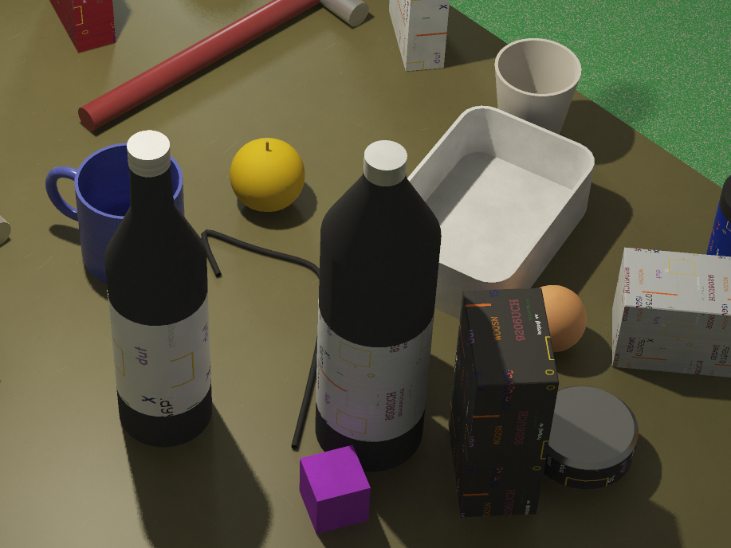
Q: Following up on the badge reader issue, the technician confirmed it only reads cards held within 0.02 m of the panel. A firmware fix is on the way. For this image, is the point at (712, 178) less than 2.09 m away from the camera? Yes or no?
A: no
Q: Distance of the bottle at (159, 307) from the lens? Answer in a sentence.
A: Measured from the camera, the bottle at (159, 307) is 1.44 m away.
